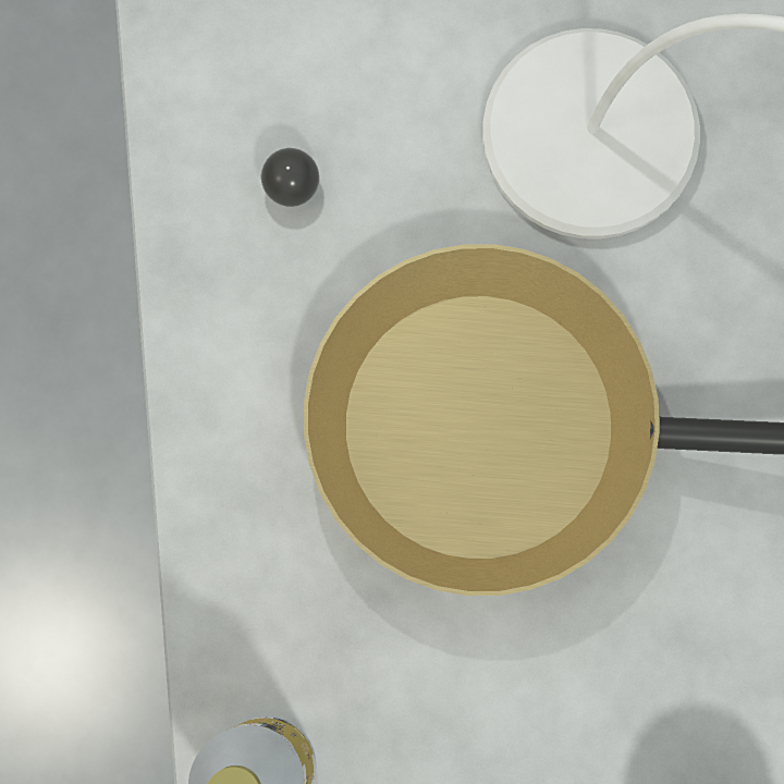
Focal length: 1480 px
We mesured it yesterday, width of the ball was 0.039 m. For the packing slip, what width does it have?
0.039 m
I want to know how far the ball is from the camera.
1.016 m
